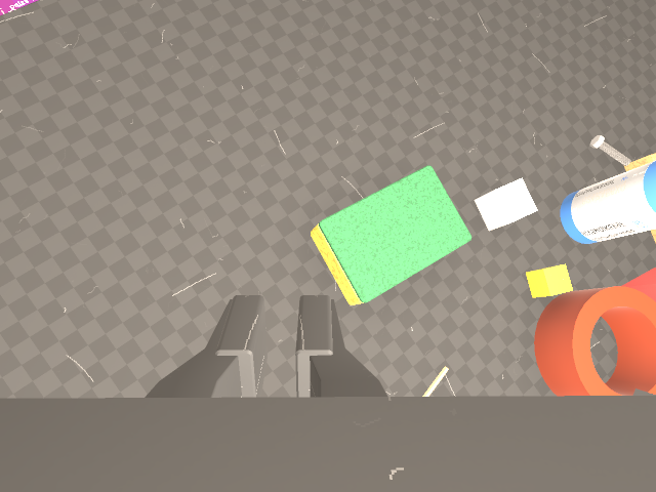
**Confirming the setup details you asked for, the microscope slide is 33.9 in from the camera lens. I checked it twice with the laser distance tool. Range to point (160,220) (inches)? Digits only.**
14.5

